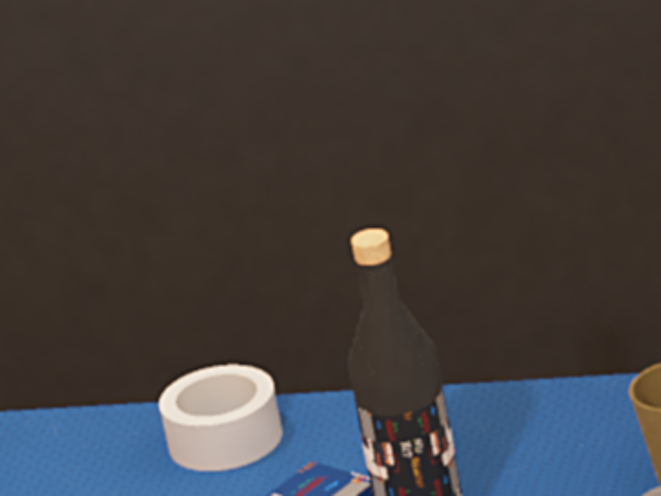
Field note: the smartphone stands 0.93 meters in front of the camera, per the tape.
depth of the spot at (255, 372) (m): 4.37
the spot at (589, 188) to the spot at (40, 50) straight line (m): 0.55
